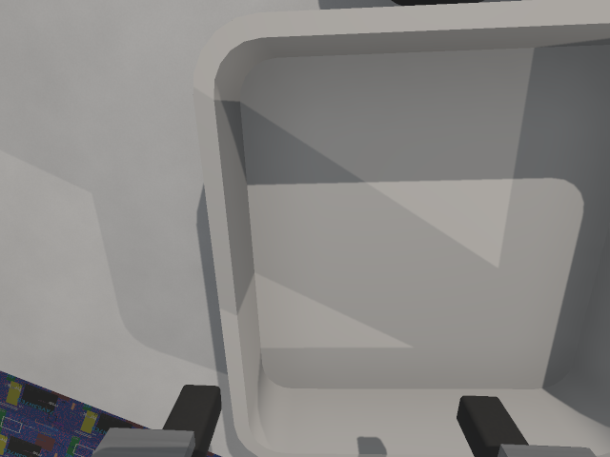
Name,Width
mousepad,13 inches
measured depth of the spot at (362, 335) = 9 inches.
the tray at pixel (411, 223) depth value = 8 inches.
